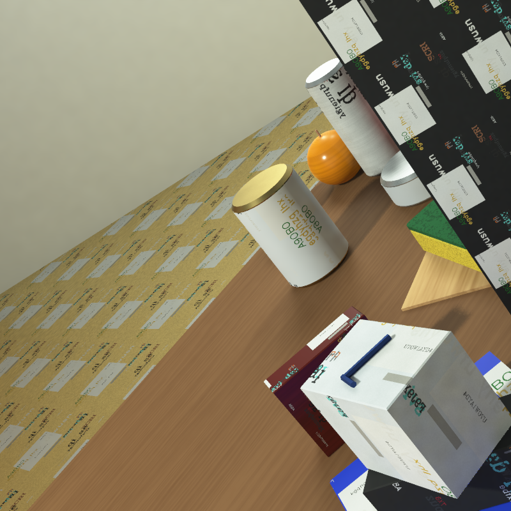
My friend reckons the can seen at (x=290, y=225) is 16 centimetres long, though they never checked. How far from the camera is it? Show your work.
True size ≈ 12.5 cm
Endpoints: (253, 177), (328, 276)
Size in the image = √((328 − 253)² + (276 − 177)²) = 124 px
Focal length ≈ 990 px
Depth = focal length × true size / size in the image = 990 × 12.5 / 124 = 99.8 cm
